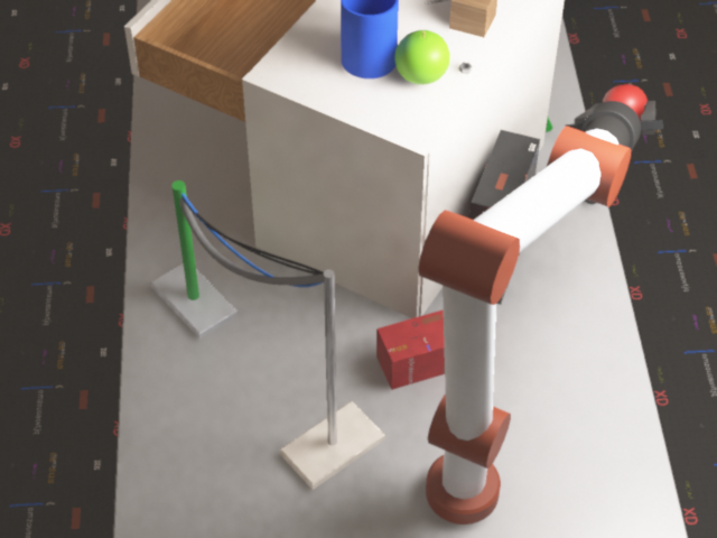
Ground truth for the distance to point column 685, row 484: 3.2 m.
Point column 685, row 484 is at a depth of 3.2 m.
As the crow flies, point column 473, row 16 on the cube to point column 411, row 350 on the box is 0.55 m.
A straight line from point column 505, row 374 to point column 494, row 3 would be 0.61 m long.
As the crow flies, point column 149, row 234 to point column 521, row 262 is 0.67 m.
